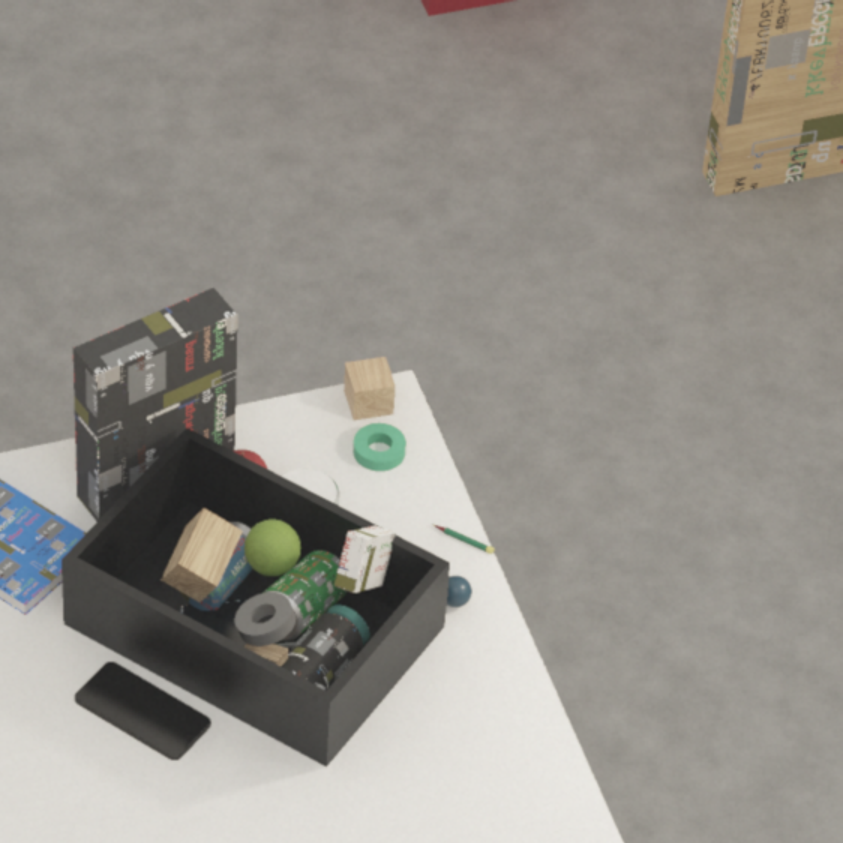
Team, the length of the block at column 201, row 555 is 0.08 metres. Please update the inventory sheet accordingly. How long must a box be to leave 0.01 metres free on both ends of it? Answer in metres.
0.1 metres
